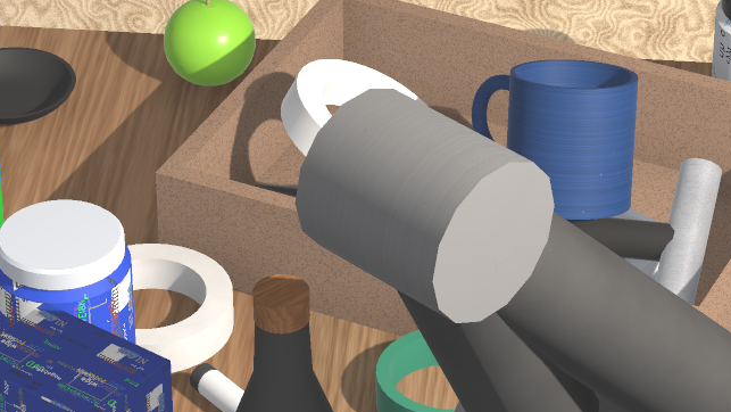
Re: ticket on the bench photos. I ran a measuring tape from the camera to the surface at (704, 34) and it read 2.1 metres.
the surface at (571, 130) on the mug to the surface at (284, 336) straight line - 0.32 metres
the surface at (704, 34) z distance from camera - 2.1 metres
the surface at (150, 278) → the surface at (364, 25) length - 0.23 metres
